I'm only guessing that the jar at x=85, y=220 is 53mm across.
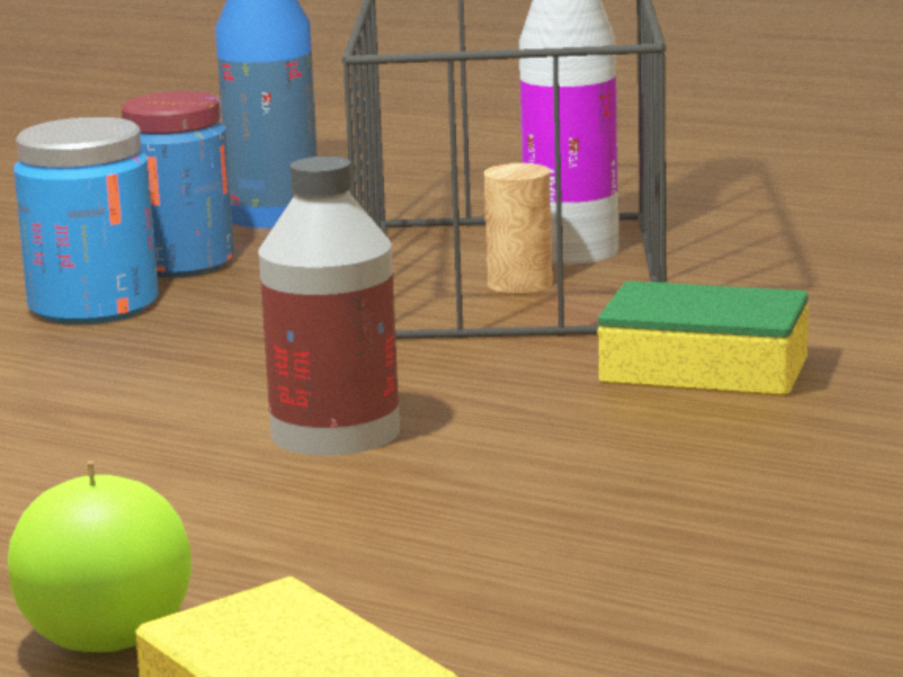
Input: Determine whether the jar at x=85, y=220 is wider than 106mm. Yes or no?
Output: No
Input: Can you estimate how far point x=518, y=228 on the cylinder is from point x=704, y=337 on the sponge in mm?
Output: Measured in 3D, the distance from point x=704, y=337 on the sponge to point x=518, y=228 on the cylinder is 205mm.
